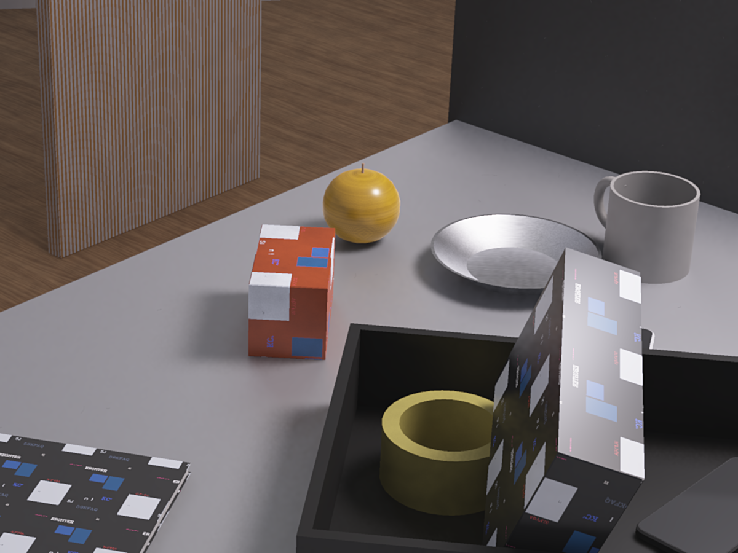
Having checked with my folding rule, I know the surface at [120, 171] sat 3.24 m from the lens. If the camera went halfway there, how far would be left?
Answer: 1.62 m
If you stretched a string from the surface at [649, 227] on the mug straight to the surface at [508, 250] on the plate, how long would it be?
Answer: about 0.14 m
